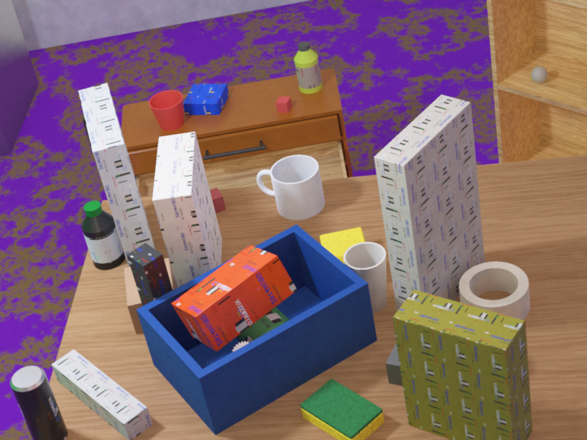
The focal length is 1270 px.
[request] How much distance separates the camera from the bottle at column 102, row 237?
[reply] 2.21 meters
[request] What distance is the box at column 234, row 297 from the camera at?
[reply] 1.89 meters
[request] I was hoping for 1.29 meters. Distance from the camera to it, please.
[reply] 1.89 meters
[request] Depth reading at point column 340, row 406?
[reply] 1.86 meters
